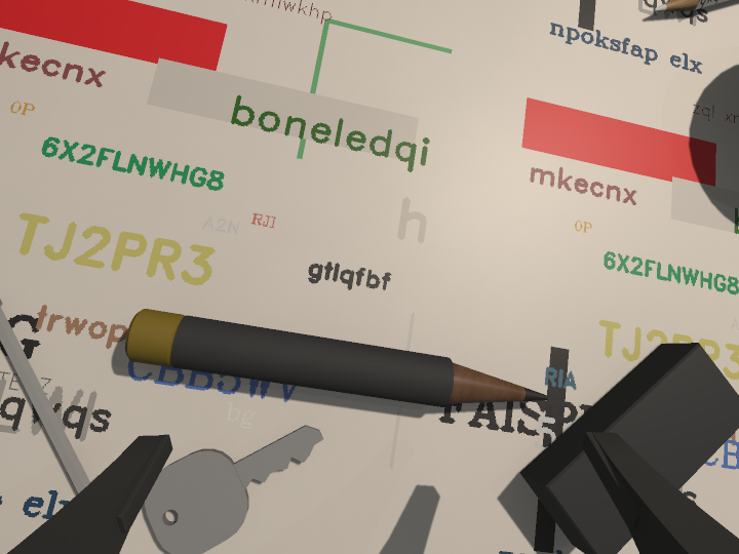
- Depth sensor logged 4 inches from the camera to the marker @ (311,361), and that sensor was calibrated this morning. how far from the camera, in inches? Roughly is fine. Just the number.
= 4
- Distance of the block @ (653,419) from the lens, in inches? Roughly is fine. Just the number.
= 4
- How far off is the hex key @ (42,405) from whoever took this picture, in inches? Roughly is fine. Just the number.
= 4
